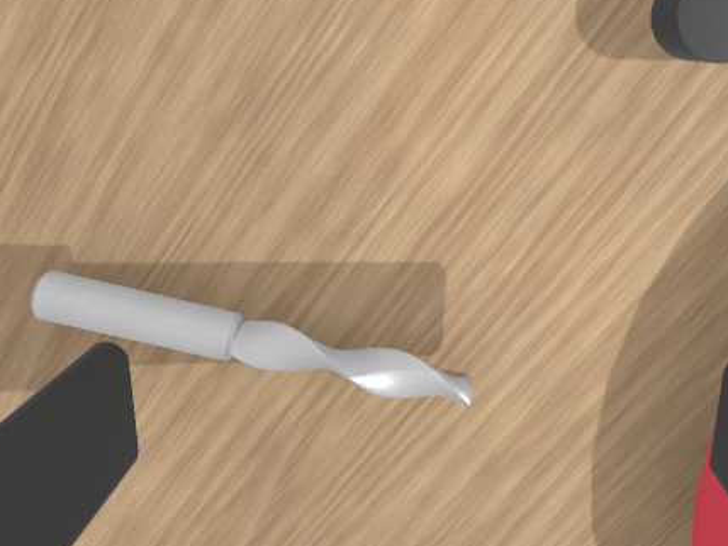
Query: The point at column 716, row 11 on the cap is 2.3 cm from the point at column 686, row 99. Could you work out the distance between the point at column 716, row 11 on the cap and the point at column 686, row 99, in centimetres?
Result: 2.3
